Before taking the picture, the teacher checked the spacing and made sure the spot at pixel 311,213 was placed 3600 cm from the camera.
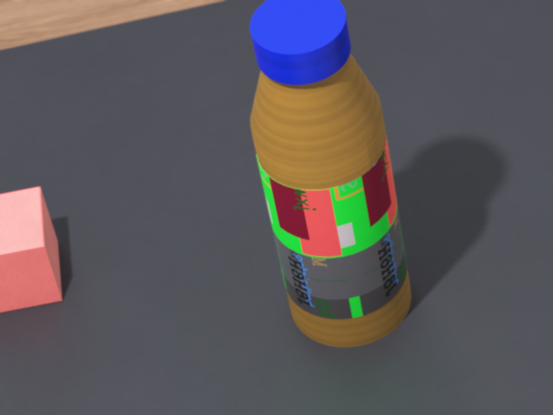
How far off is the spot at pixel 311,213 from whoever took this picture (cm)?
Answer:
That 3600 cm doesn't fit this picture. I'd estimate 73.7 cm.
